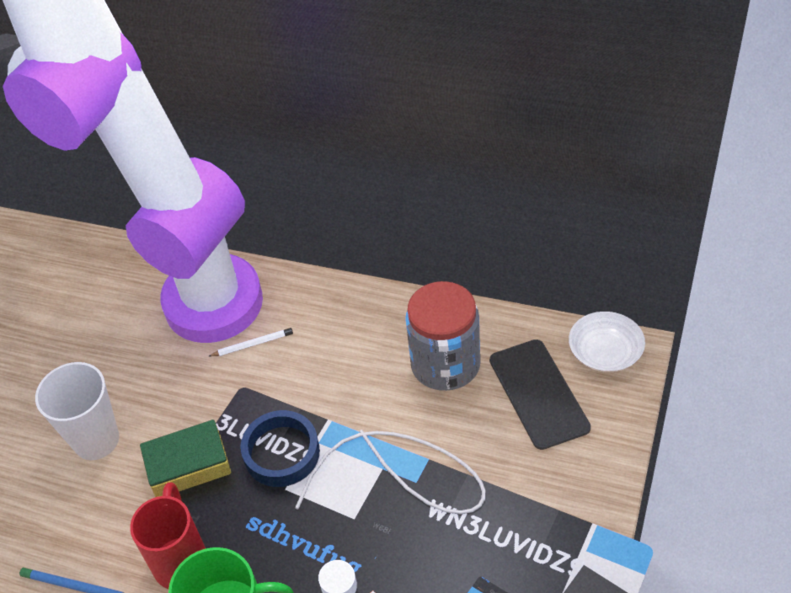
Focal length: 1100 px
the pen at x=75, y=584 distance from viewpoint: 1.3 m.
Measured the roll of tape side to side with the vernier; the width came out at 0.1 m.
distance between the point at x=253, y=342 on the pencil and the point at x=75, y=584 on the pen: 0.4 m.
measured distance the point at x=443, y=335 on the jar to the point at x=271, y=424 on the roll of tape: 0.3 m.
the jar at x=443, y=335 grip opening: 0.1 m.
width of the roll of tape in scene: 0.1 m.
